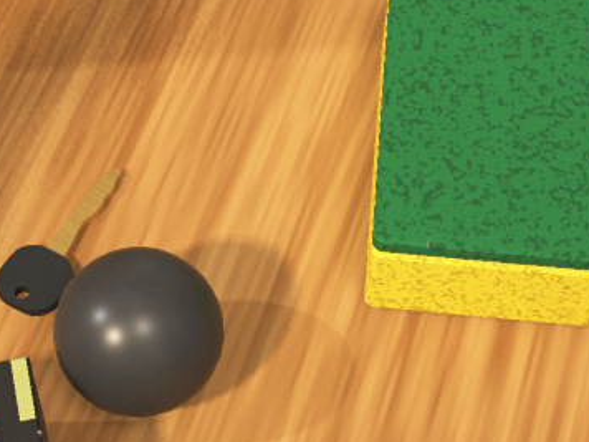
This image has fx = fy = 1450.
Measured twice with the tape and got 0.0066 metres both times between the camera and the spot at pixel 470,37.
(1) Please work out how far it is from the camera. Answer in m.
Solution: I think there's been a mix-up: it looks like 0.407 metres, not 0.0066 metres.
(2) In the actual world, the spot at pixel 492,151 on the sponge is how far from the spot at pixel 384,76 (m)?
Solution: About 0.037 metres
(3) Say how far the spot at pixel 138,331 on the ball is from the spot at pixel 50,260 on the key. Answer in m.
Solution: About 0.063 metres
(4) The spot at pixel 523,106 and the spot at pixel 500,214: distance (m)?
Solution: About 0.037 metres
